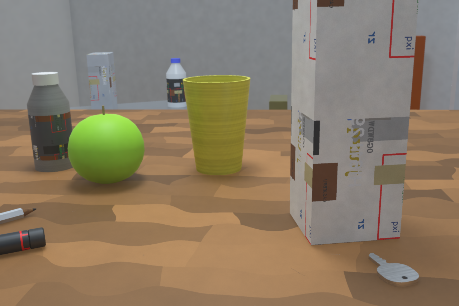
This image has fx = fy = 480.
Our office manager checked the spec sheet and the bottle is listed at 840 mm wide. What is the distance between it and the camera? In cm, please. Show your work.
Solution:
840 mm can't be right, so I'll go by the picture.
Physical span ≈ 4.8 cm
Endpoints: (29, 124), (70, 119)
Span in the image = √((70 - 29)² + (124 - 119)²) = 41 px
Distance = focal length × physical span / span in the image = 480 × 4.8 / 41 = 56.2 cm
